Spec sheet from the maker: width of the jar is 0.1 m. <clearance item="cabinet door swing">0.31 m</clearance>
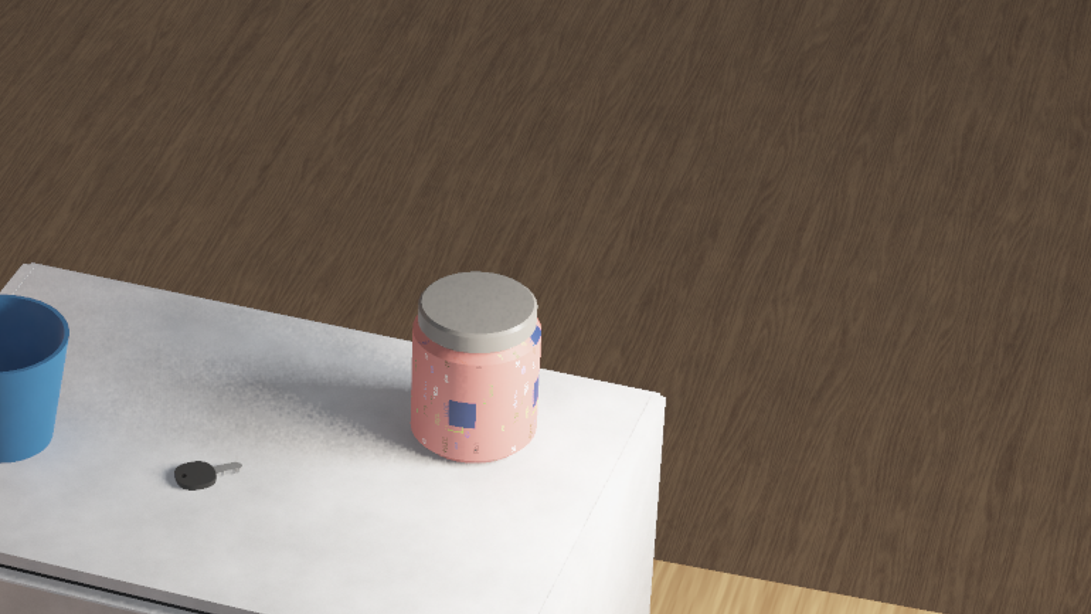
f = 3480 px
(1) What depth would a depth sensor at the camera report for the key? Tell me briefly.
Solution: 2.78 m.
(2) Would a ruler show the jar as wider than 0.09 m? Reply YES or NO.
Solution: YES
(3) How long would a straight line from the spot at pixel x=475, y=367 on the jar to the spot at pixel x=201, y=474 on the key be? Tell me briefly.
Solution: It comes to 0.24 m.
